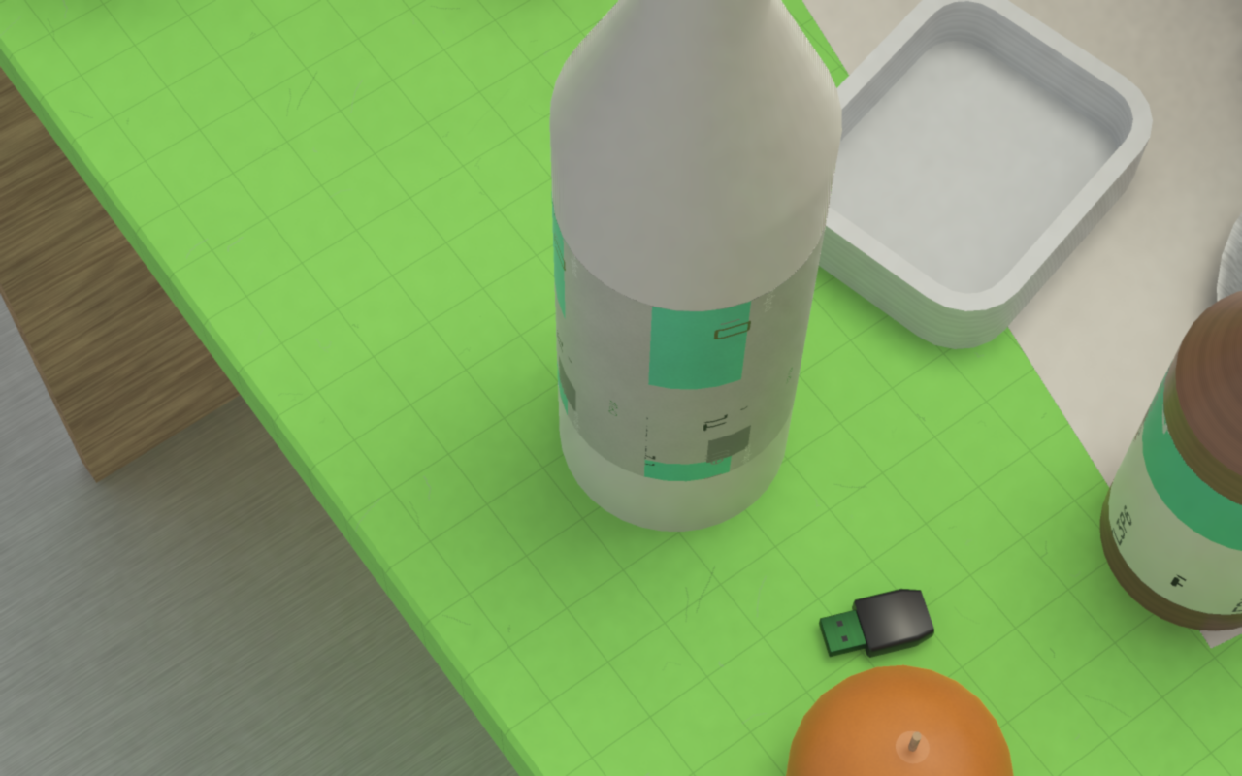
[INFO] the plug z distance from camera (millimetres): 716
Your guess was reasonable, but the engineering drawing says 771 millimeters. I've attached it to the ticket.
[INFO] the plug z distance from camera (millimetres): 771
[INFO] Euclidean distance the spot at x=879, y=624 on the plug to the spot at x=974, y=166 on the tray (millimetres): 192
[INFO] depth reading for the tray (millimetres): 859
